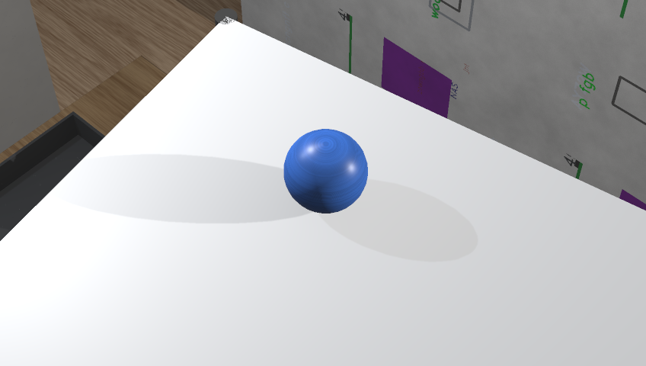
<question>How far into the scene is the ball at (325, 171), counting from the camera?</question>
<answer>51.8 centimeters</answer>
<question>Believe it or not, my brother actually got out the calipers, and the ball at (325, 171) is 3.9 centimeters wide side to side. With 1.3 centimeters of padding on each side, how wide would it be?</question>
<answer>6.5 centimeters</answer>
